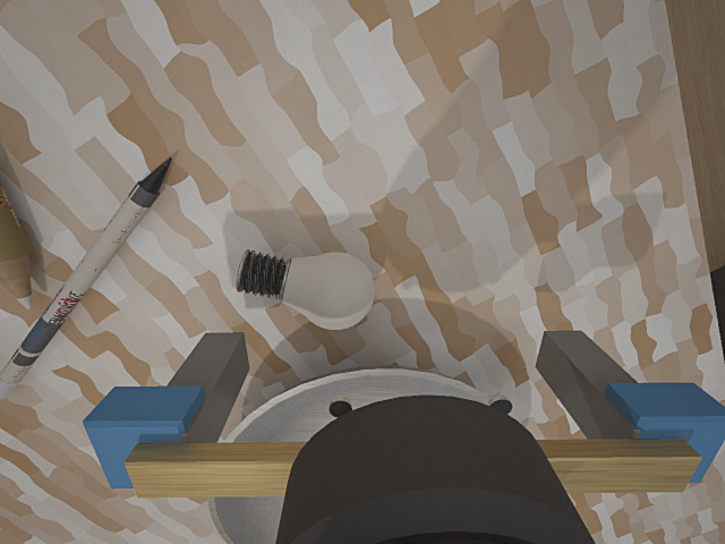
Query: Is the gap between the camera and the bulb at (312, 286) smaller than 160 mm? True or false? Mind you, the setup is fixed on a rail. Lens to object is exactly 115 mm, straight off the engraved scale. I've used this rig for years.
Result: True.
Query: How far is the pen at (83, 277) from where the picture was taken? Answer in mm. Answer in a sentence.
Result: The distance from the camera to the pen at (83, 277) is 126 mm.
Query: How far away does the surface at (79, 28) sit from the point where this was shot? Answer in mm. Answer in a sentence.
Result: The surface at (79, 28) sits 104 mm from the camera.
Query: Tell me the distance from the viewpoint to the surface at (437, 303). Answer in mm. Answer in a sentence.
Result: Relative to the camera, the surface at (437, 303) sits at a depth of 149 mm.
